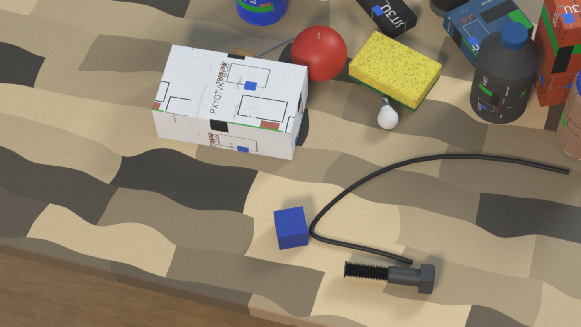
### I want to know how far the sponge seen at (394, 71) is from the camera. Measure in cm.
142 cm

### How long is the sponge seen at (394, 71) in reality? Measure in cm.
10 cm

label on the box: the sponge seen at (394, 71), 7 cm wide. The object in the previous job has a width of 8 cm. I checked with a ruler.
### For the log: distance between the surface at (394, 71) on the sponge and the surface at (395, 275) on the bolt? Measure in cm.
28 cm

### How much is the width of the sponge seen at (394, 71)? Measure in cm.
7 cm

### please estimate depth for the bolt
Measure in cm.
134 cm

